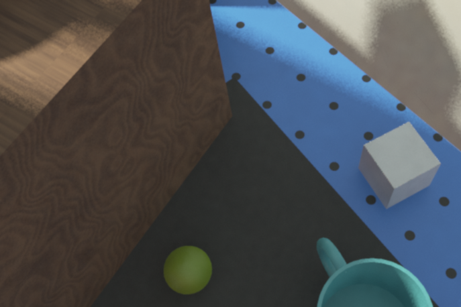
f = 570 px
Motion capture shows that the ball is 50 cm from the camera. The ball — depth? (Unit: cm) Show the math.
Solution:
Distance = 50.0 cm (as stated)
No estimate is needed, so the answer is 50.0 cm.
